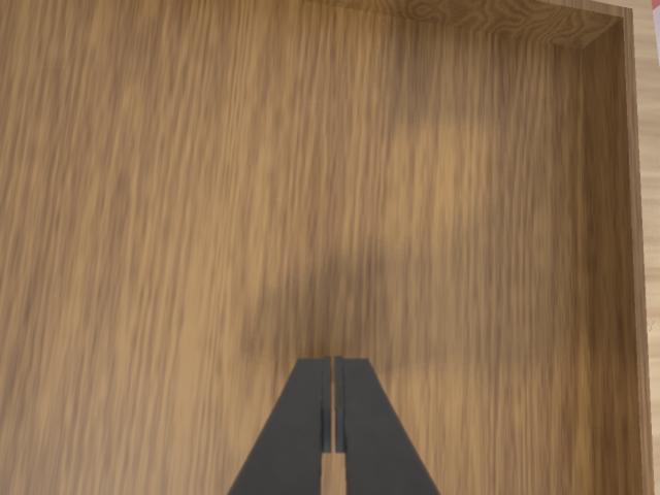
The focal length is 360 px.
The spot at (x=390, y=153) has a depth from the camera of 0.122 m.
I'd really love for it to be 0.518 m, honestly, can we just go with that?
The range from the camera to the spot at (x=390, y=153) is 0.122 m.
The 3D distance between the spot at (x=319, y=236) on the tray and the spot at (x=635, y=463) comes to 0.116 m.
